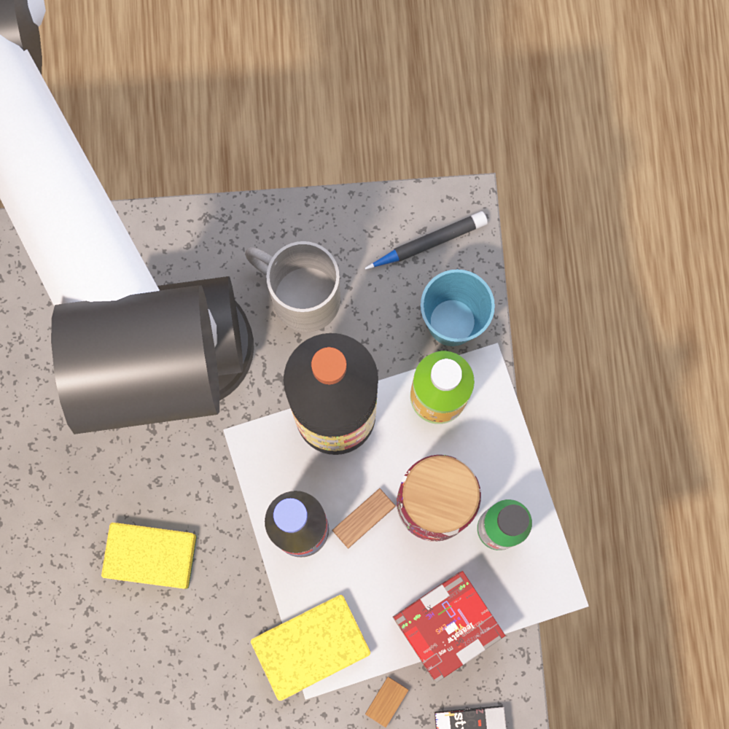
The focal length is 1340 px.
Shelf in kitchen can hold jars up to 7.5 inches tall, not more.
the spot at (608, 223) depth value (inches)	84.5
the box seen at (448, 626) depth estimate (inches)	53.7
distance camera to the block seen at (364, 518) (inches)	56.4
